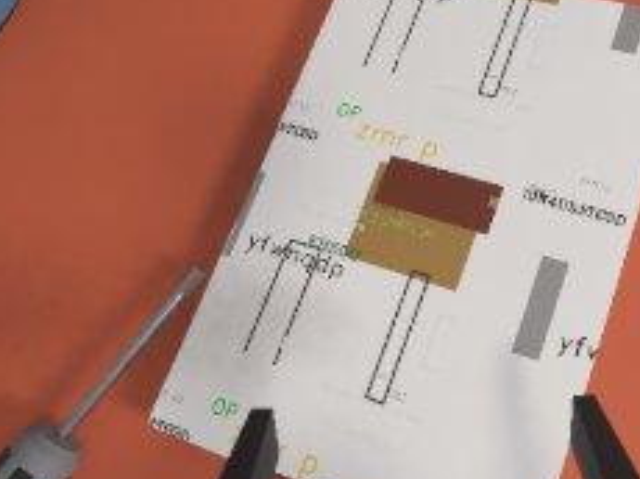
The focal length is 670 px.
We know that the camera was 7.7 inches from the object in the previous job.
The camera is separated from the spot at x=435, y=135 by 9 inches.
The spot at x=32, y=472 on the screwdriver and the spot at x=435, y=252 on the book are 5.7 inches apart.
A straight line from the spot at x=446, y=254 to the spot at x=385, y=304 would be 1 inch long.
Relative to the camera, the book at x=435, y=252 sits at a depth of 8.5 inches.
